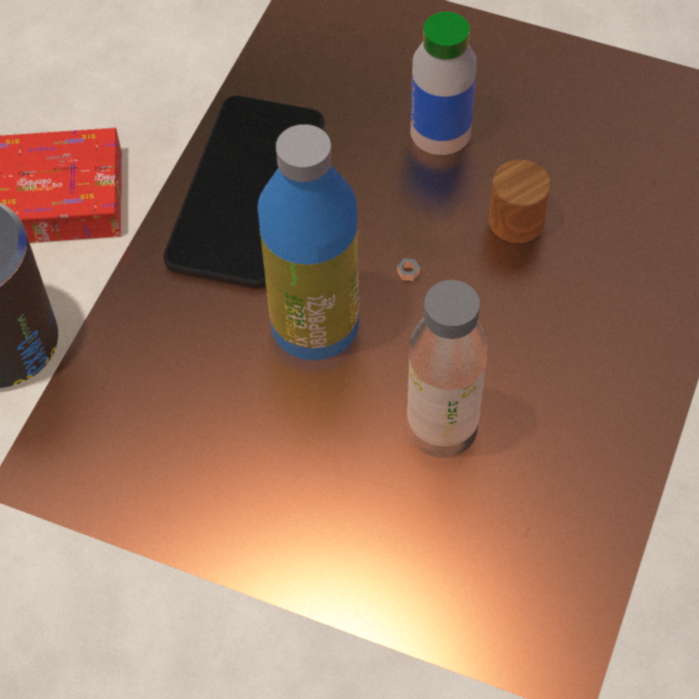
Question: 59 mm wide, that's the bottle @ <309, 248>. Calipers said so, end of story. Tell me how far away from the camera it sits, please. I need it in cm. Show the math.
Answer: Actual span: about 5.9 cm, as given
Opposite edges: (261, 244), (356, 240)
Span in the image = sqrt((356 - 261)^2 + (244 - 240)^2) = 95 px
Focal length: about 1470 px
Depth = focal length * actual span / span in the image = 1470 * 5.9 / 95 = 91.3 cm
